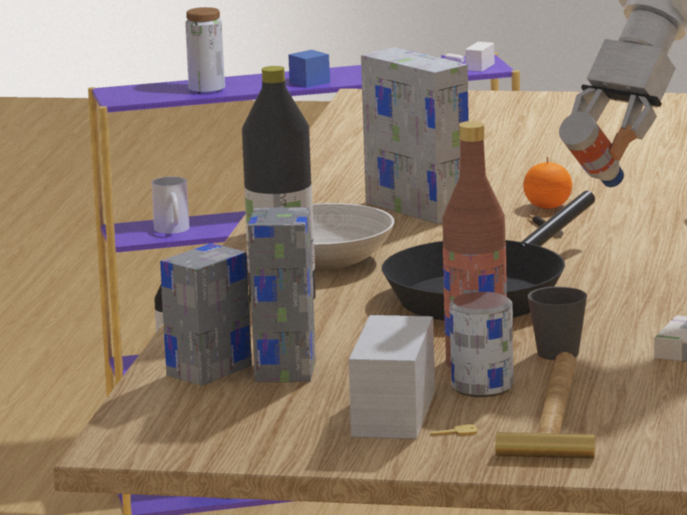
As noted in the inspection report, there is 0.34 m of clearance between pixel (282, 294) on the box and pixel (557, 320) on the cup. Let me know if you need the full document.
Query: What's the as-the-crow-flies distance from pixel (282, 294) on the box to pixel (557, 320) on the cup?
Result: You said it's 0.34 m.
